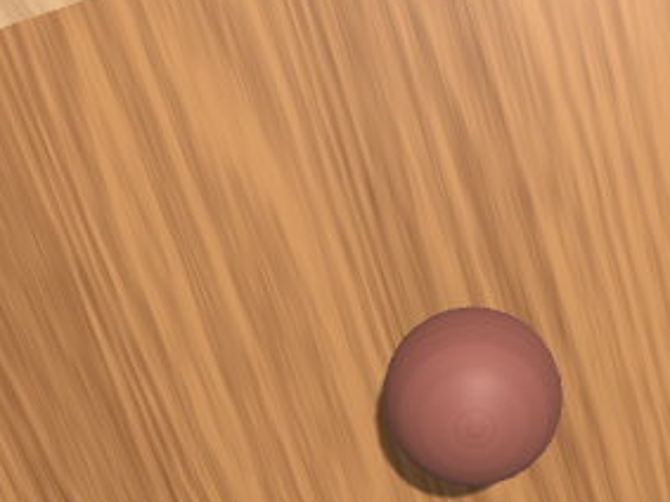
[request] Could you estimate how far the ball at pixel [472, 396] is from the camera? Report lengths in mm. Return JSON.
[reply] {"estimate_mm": 212}
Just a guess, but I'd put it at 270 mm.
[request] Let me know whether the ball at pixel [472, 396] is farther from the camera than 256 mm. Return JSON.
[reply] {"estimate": false}
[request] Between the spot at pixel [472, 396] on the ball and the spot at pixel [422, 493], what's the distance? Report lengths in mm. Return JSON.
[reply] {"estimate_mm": 81}
